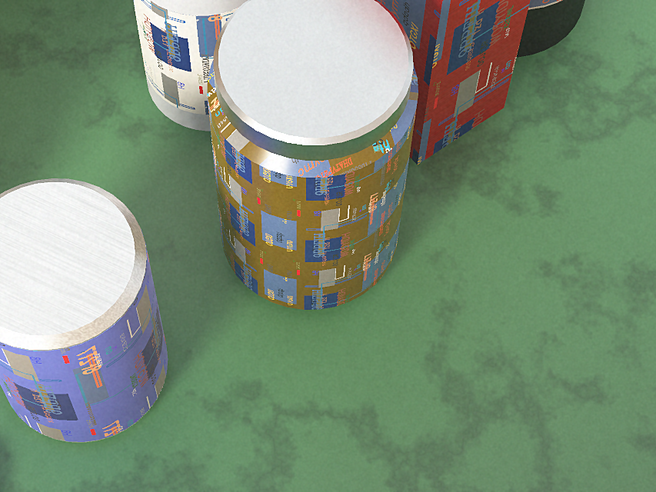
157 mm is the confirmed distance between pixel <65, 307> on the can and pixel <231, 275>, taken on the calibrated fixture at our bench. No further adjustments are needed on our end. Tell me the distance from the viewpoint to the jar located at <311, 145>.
571 mm

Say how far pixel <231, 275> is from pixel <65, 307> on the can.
157 mm

